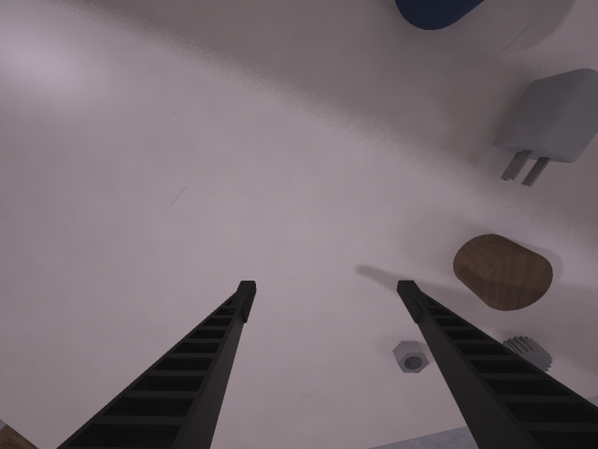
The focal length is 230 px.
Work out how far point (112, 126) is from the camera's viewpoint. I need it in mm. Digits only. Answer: 166
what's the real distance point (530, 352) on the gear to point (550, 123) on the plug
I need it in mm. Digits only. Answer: 200
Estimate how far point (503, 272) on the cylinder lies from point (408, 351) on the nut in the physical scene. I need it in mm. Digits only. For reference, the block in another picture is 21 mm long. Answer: 108
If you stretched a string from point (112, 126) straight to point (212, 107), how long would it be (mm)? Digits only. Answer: 74
